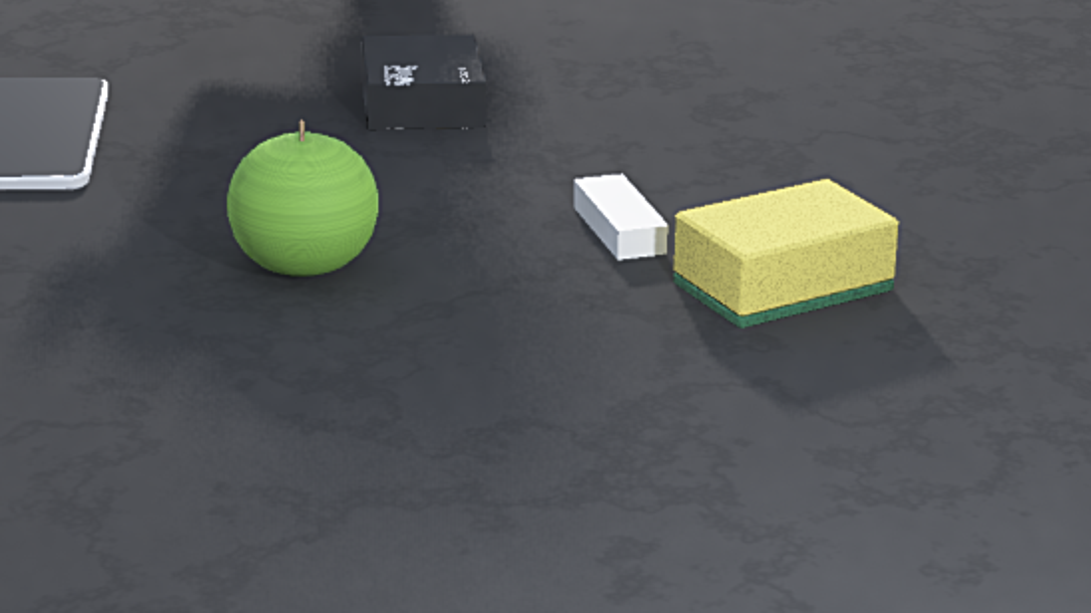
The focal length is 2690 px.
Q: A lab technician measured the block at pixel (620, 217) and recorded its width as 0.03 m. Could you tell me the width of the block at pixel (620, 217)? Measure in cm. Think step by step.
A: True span = 3.0 cm (your figure)
Answer: 3.0 cm
